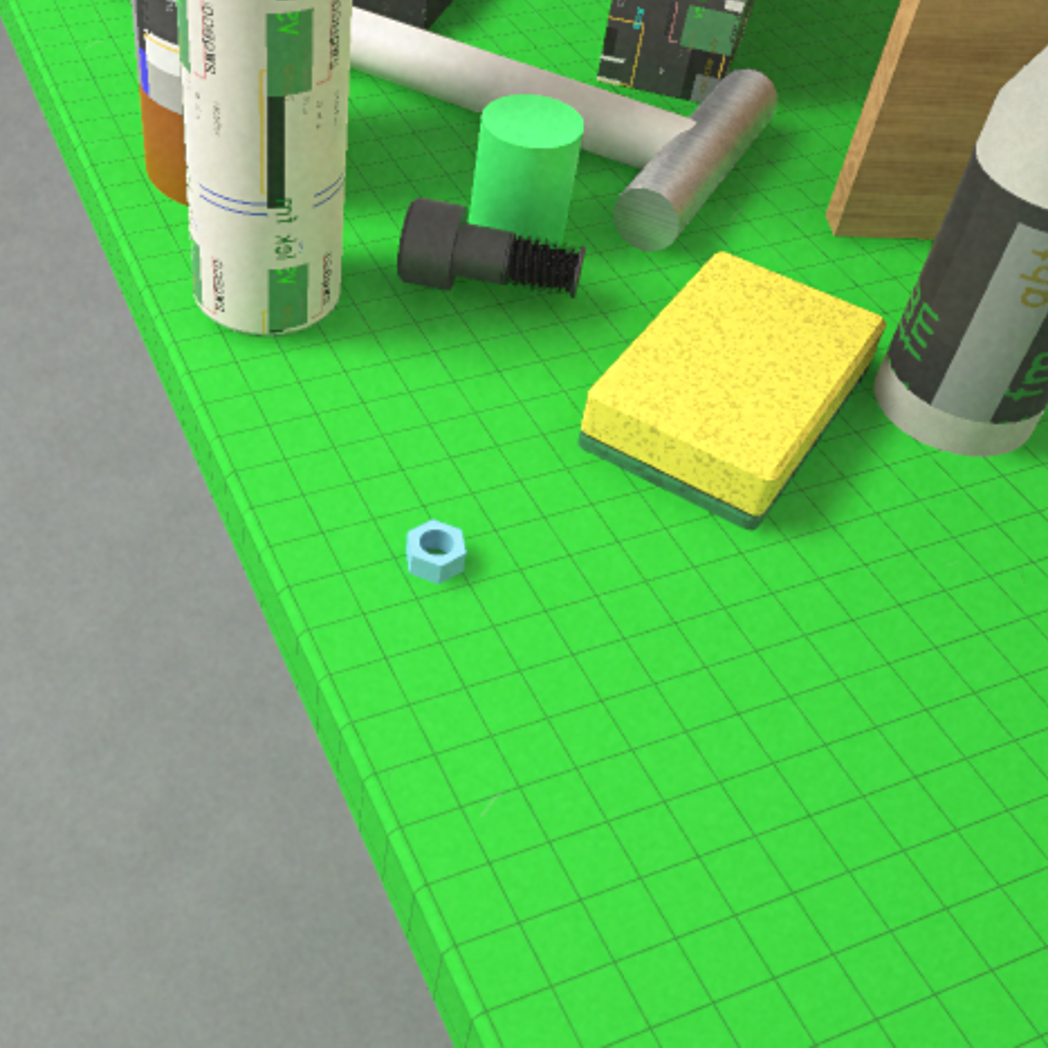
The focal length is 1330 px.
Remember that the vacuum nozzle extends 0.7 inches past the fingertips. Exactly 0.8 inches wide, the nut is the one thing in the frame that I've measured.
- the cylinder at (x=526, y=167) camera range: 23.1 inches
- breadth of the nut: 0.8 inches
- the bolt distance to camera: 22.8 inches
